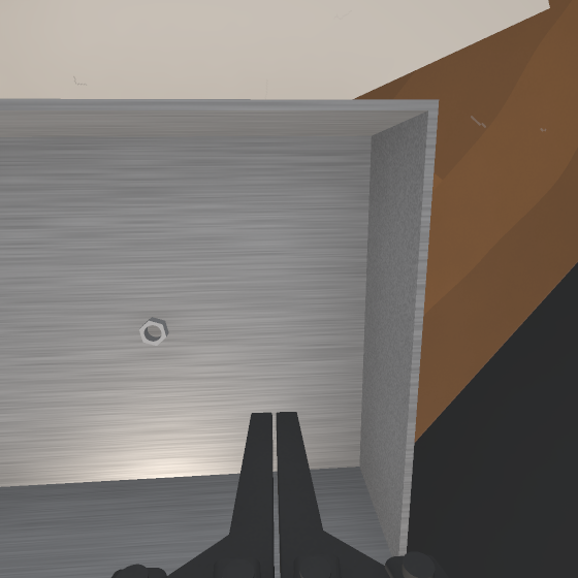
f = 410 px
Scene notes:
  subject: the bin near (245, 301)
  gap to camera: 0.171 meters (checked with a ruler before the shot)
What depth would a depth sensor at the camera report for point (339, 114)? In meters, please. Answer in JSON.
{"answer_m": 0.109}
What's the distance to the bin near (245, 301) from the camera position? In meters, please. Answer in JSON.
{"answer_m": 0.171}
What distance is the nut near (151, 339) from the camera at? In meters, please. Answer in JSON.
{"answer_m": 0.169}
